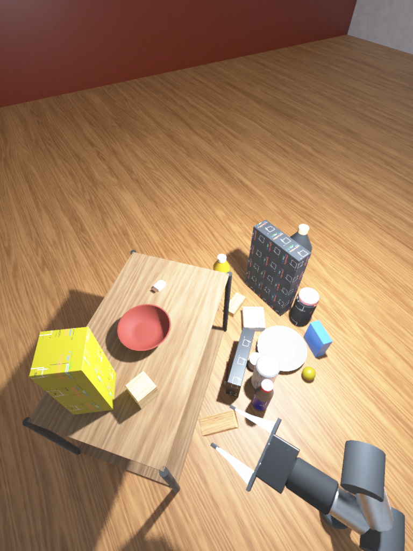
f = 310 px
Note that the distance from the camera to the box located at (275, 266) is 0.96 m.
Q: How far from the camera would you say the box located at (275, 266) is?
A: 0.96 m, going by the figure you gave.
